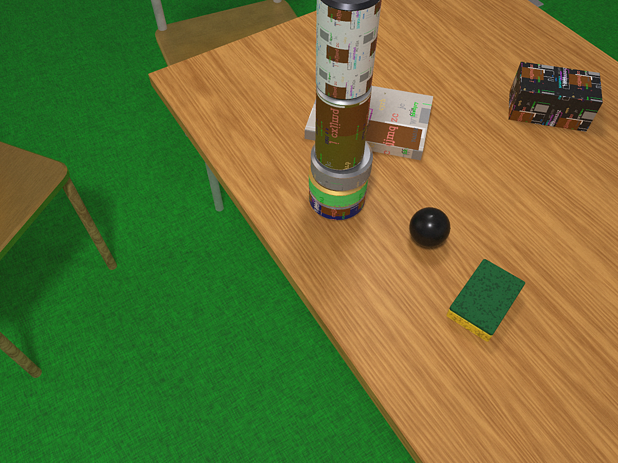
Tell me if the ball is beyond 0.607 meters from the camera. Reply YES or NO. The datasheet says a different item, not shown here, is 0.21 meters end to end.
YES
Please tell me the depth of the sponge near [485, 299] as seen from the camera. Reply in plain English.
The depth is 0.72 meters.
